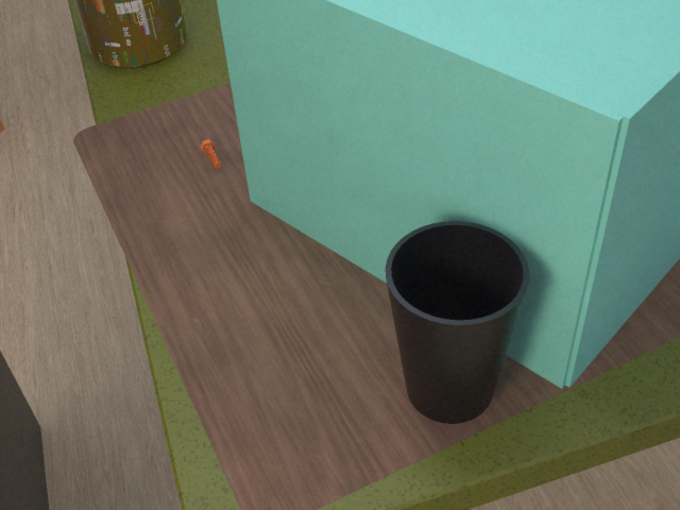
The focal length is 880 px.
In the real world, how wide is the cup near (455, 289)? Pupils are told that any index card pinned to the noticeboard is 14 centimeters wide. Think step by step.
Depth ≈ 44.2 cm
Edges: (390, 301), (510, 339)
Apparent size = √((510 − 390)² + (339 − 301)²) = 126 px
Physical size = depth × apparent size ÷ focal length = 44.2 × 126 ÷ 880 = 6.3 cm
